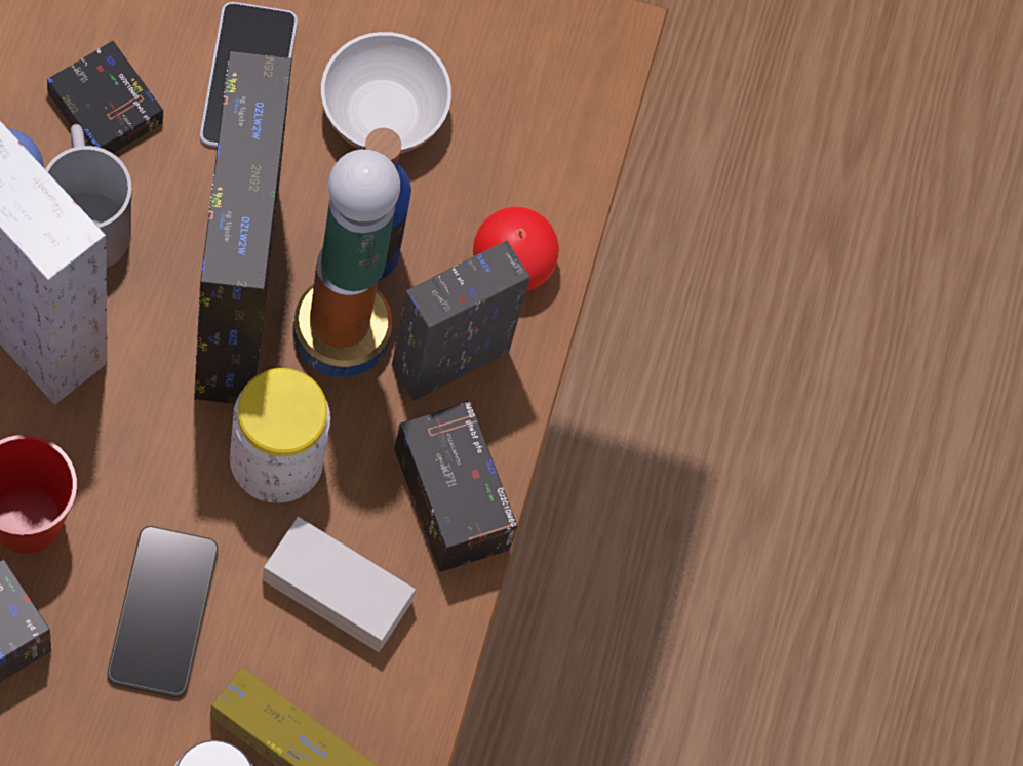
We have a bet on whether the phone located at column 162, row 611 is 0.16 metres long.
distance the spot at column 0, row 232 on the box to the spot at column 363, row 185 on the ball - 0.3 metres
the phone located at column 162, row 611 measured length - 0.14 metres
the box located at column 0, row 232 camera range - 2.86 metres
